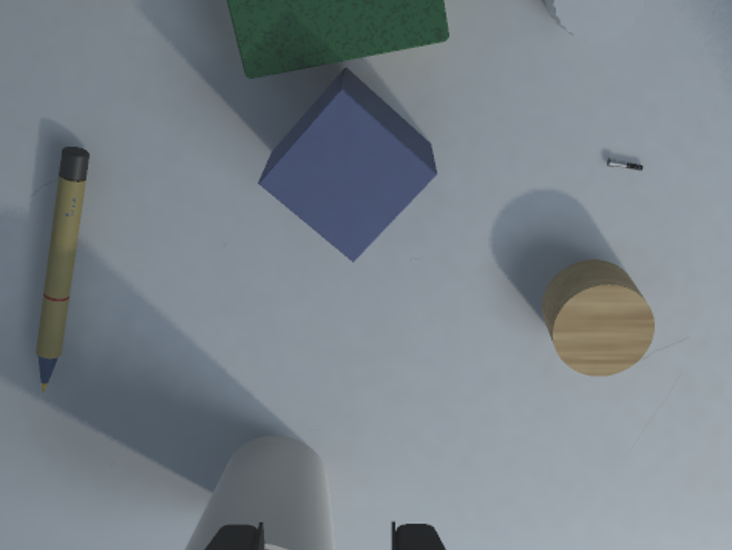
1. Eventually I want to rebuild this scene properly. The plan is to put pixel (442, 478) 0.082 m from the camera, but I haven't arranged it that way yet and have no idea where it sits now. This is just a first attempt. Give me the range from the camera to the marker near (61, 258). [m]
0.466 m
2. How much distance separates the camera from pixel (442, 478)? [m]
0.528 m
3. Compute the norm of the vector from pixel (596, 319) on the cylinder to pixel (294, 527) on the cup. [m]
0.179 m
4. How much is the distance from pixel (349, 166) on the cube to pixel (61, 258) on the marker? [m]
0.166 m
